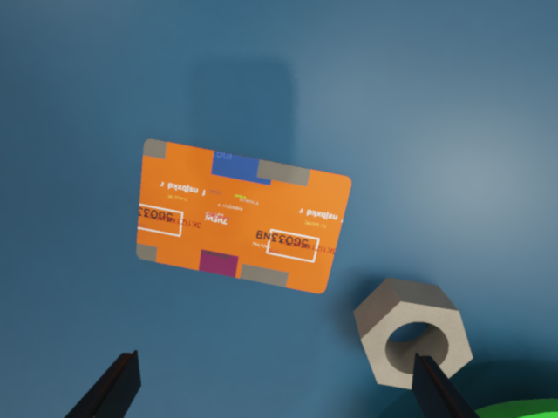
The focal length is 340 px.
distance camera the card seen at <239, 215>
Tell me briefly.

Seen from the camera, the card seen at <239, 215> lies at a depth of 144 mm.

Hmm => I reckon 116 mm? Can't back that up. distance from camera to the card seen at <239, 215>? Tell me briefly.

The range from the camera to the card seen at <239, 215> is 144 mm.

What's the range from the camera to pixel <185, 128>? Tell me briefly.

The depth of pixel <185, 128> is 137 mm.

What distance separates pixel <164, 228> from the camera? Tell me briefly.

The range from the camera to pixel <164, 228> is 148 mm.

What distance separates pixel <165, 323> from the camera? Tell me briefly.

The z-distance from the camera to pixel <165, 323> is 162 mm.

